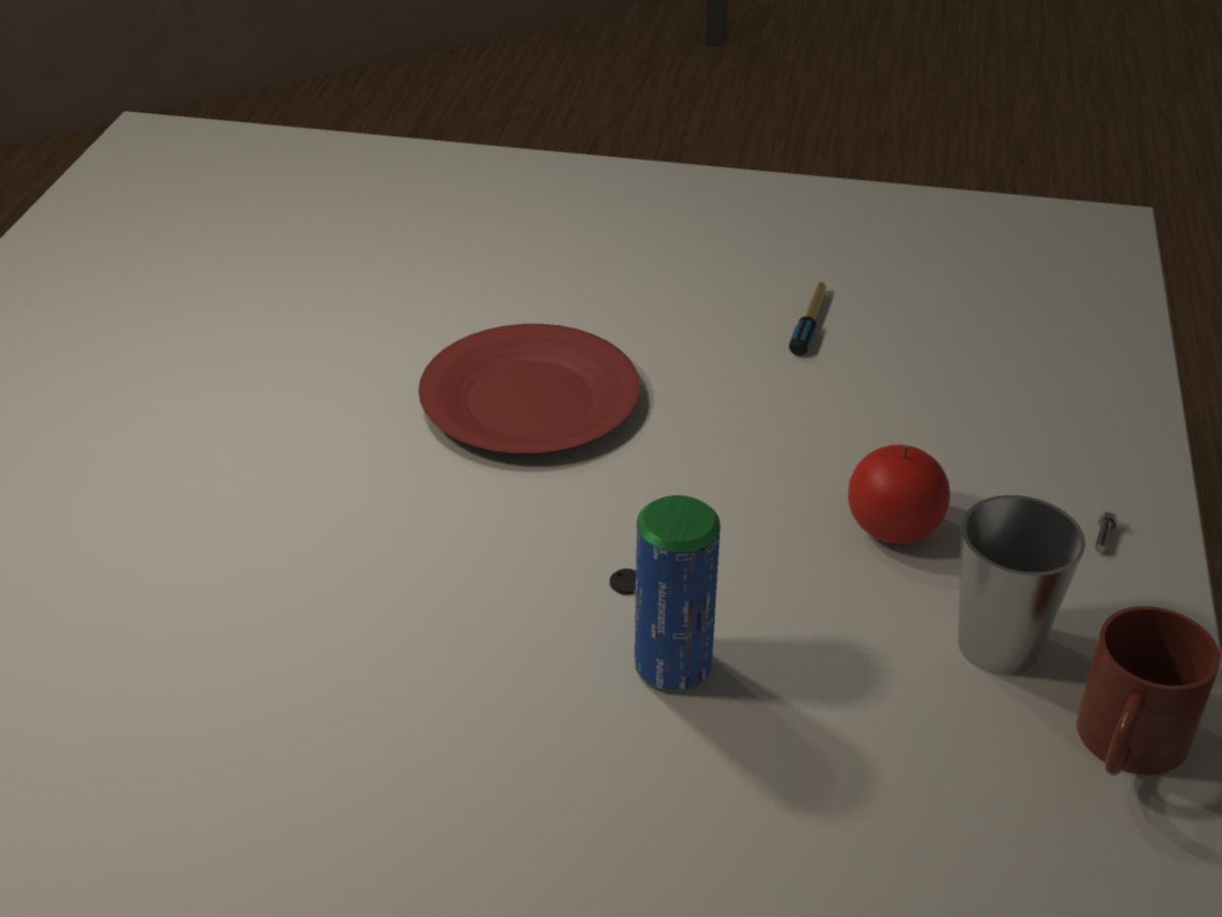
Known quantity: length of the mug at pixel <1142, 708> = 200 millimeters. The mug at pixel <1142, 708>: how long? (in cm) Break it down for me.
Physical size = 20.0 cm, as given
Answer: 20.0 cm
